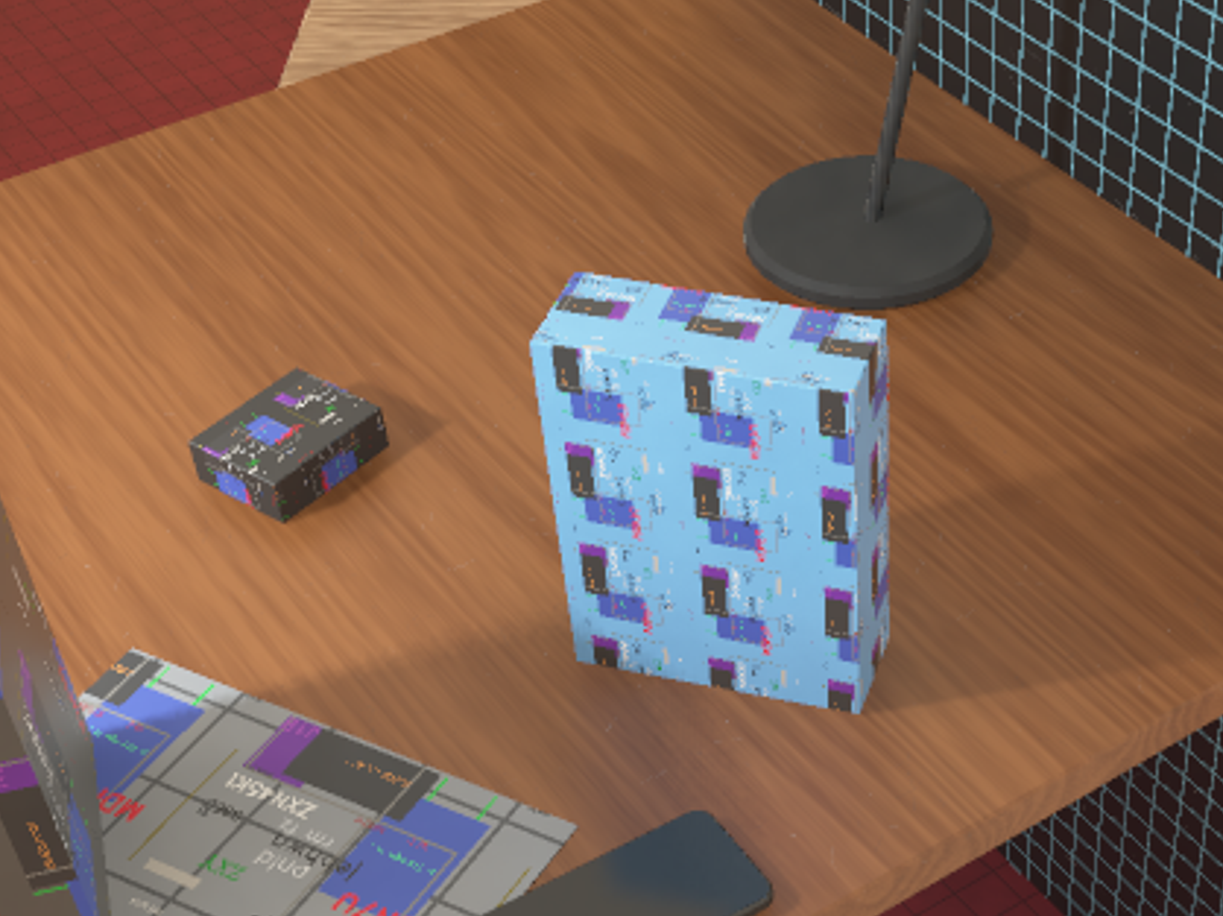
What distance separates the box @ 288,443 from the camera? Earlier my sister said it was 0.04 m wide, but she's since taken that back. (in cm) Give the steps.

Real span ≈ 9.5 cm
Edge pixels: (224, 491), (354, 396)
Apparent span = sqrt((354 - 224)^2 + (491 - 396)^2) = 161 px
Focal length ≈ 2200 px
Depth = focal length * real span / apparent span = 2200 * 9.5 / 161 = 129.8 cm
